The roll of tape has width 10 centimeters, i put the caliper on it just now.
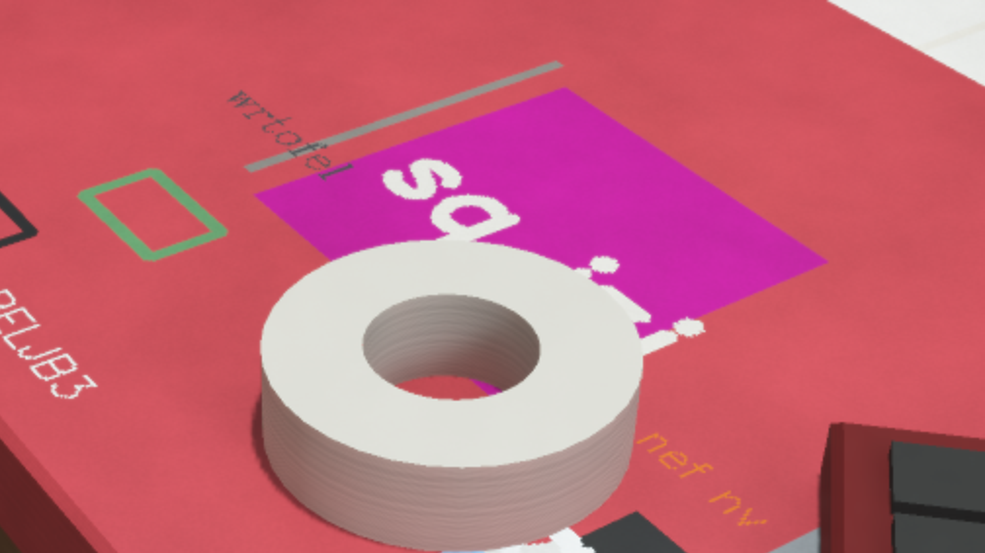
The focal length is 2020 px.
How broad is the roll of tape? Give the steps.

Physical size = 10.0 cm (from the question)
There's nothing to calculate: the width is 10.0 cm.
